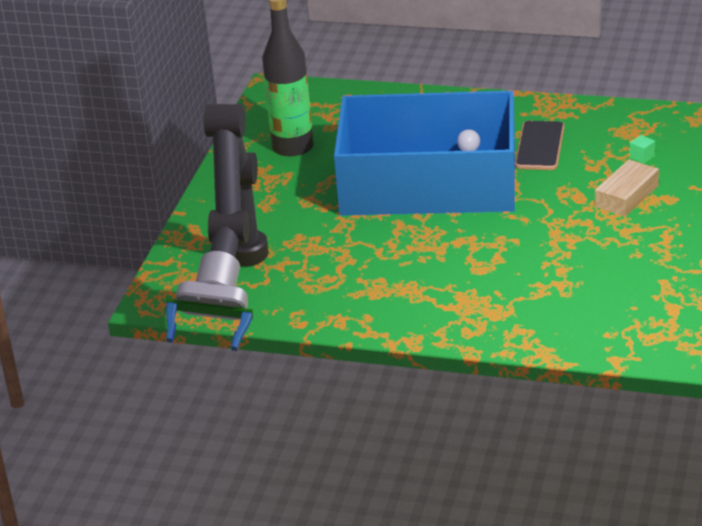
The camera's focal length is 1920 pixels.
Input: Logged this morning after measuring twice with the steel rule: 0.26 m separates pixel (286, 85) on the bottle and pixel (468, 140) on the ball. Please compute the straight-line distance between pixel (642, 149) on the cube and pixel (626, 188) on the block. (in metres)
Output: 0.11 m.
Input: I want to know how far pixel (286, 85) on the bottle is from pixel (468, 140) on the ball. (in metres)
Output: 0.26 m.
